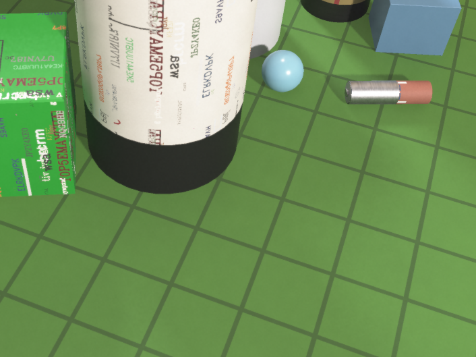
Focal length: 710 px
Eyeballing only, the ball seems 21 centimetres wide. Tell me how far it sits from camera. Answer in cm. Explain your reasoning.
Physical span ≈ 2.5 cm
Edge pixels: (261, 70), (303, 70)
Span in the image = 303 - 261 = 42 px
Depth = focal length * physical span / span in the image = 710 * 2.5 / 42 = 42.3 cm
